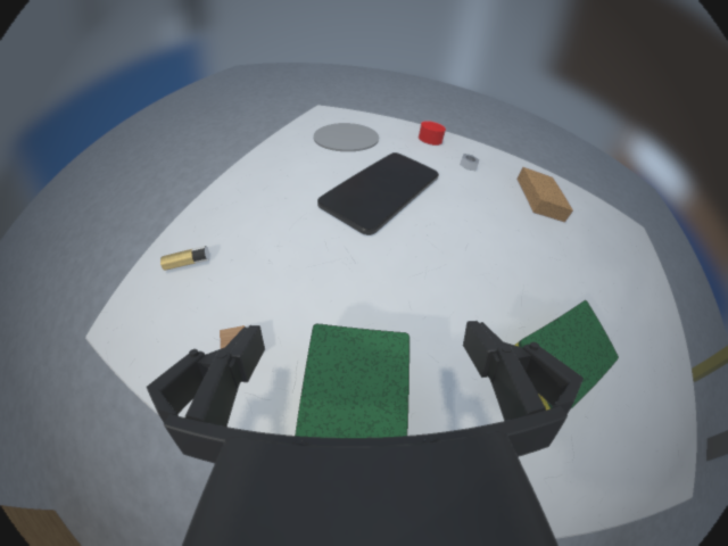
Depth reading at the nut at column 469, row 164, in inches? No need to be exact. 13 inches
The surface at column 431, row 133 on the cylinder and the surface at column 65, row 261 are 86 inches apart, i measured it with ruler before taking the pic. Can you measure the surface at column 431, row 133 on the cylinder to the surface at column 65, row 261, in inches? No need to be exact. 86 inches
